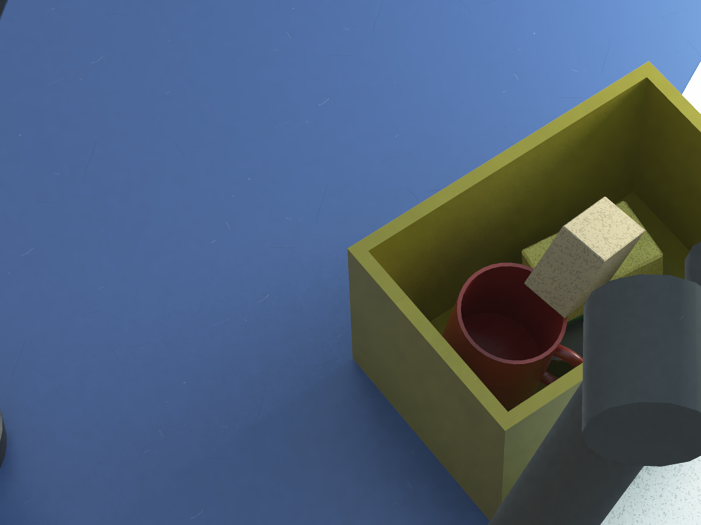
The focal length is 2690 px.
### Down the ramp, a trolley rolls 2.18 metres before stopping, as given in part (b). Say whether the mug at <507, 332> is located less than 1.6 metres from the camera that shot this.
No.

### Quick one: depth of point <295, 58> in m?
About 2.39 metres.

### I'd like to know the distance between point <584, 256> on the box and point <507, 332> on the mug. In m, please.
About 0.15 metres.

